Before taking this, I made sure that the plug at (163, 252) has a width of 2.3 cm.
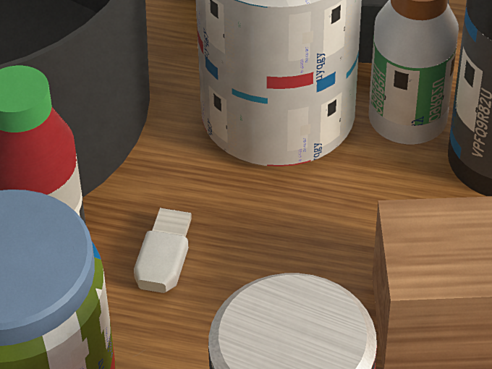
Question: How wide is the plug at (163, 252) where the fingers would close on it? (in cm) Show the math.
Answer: Real span ≈ 2.3 cm, as given
Answer: 2.3 cm
